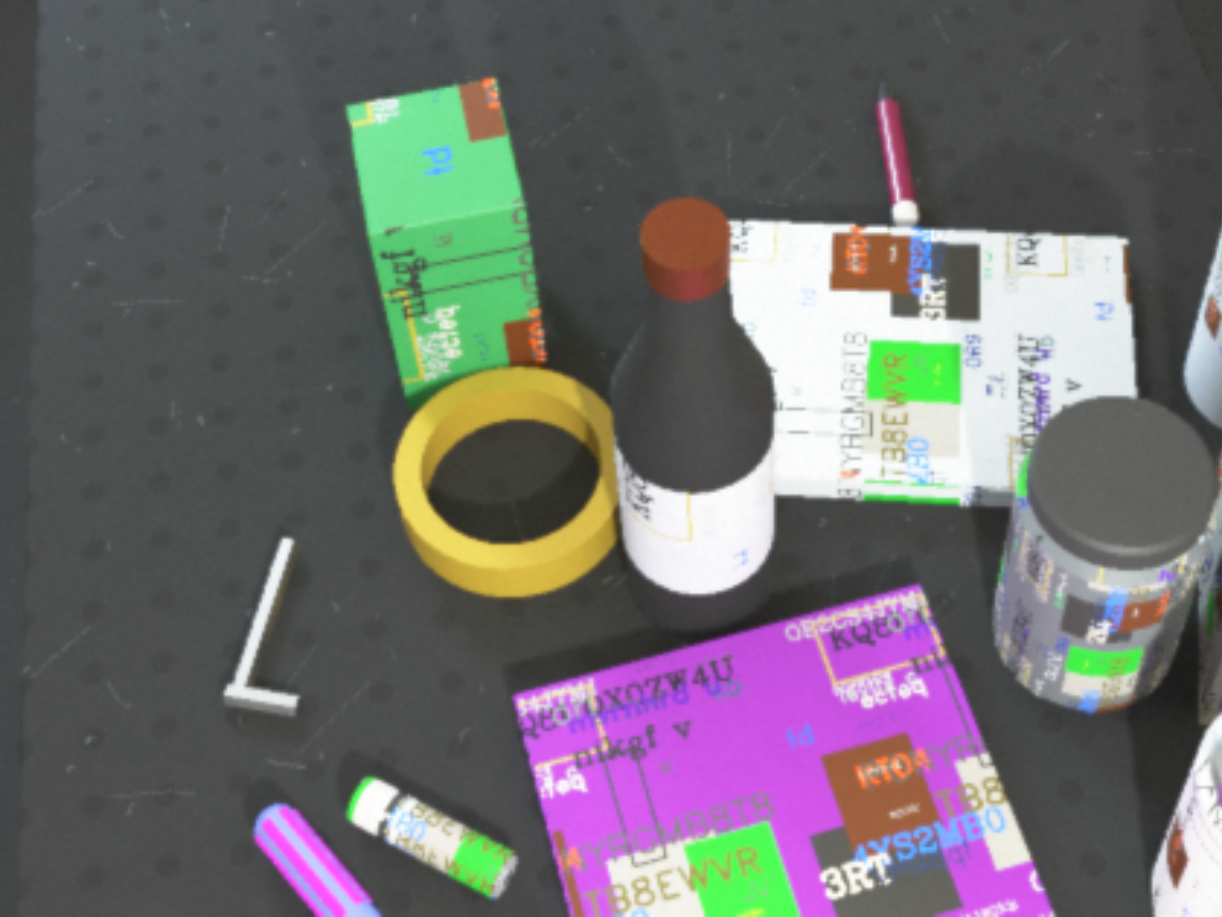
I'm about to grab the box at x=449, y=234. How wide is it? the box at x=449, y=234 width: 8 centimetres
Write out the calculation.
Real span = 8.0 cm (your figure)
No estimate is needed, so the answer is 8.0 cm.
